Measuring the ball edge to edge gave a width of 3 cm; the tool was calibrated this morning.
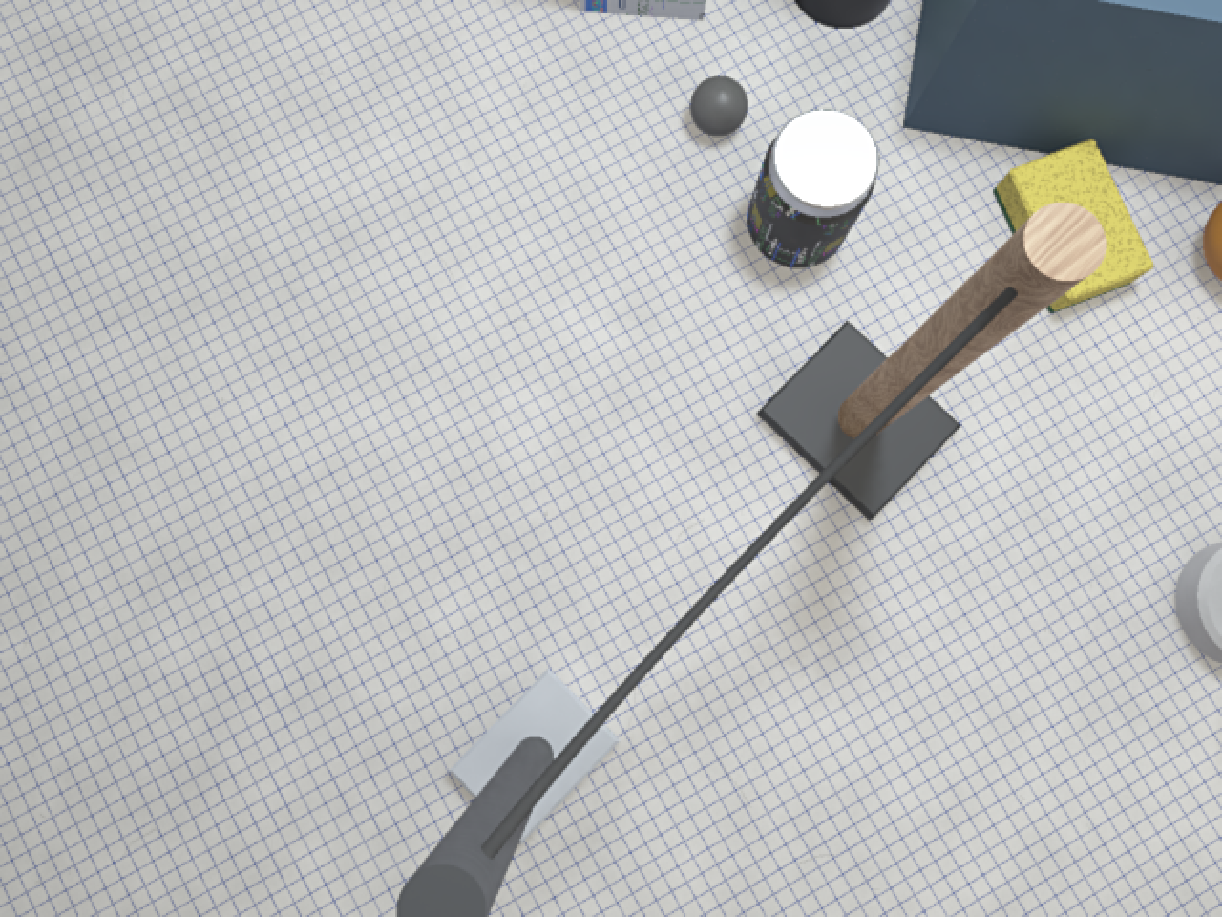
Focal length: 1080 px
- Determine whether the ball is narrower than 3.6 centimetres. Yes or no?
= yes
